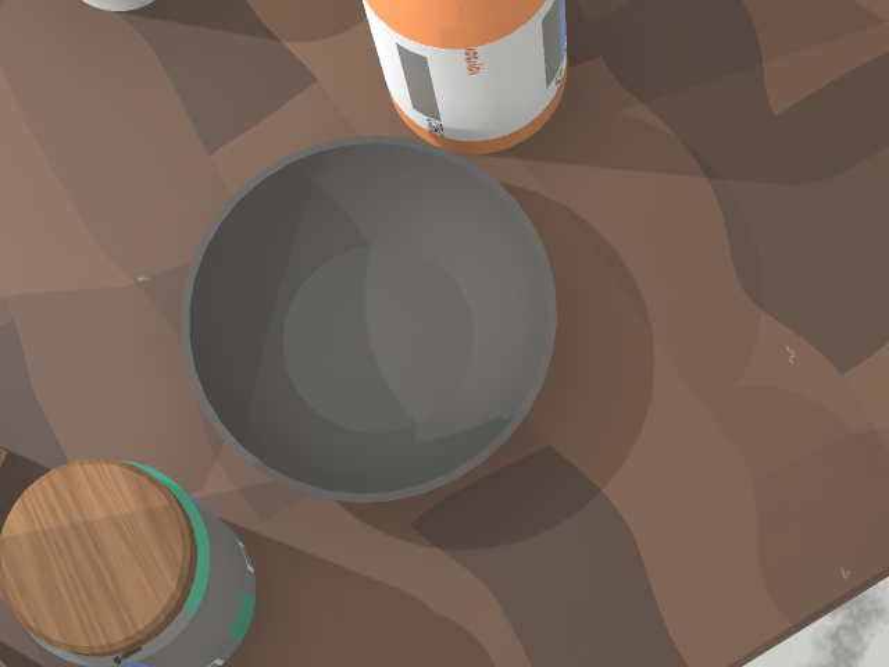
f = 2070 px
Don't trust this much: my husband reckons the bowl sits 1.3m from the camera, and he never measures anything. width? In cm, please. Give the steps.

Distance ≈ 70.9 cm
Edge pixels: (236, 451), (500, 187)
Span in the image = √((500 − 236)² + (451 − 187)²) = 373 px
Real span = distance × span in the image ÷ focal length = 70.9 × 373 ÷ 2070 = 12.8 cm
